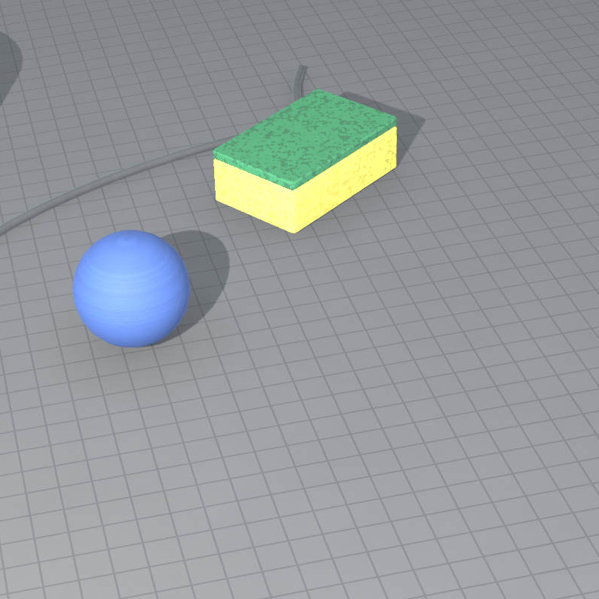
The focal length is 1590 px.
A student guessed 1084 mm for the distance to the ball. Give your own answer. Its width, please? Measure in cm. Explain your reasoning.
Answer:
Depth ≈ 88.5 cm
Opposite edges: (73, 288), (189, 288)
Size in pixels = 189 − 73 = 116 px
Physical size = depth × size in pixels ÷ focal length = 88.5 × 116 ÷ 1590 = 6.5 cm
